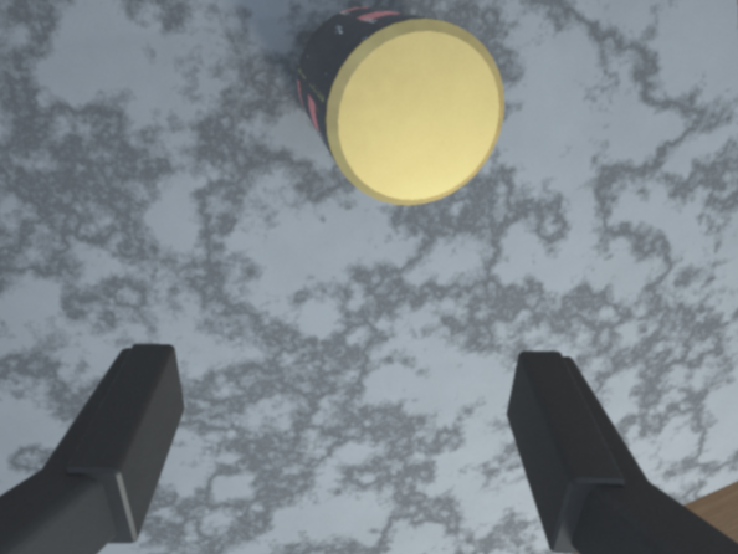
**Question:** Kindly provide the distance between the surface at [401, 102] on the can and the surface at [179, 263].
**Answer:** Around 19 centimetres

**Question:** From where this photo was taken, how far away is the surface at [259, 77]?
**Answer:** Around 30.8 centimetres

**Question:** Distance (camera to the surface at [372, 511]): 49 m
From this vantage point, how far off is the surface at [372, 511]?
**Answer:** That 49 m doesn't fit this picture. I'd estimate 48.7 centimetres.

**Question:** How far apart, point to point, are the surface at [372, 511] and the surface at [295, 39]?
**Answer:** Around 37.5 centimetres

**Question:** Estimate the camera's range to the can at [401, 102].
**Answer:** Around 22.1 centimetres

